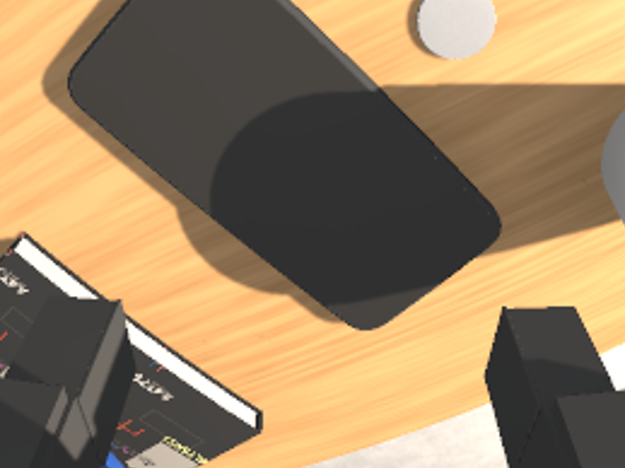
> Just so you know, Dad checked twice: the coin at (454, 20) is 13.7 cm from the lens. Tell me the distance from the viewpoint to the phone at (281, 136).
14.8 cm
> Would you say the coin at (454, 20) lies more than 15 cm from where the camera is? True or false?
False
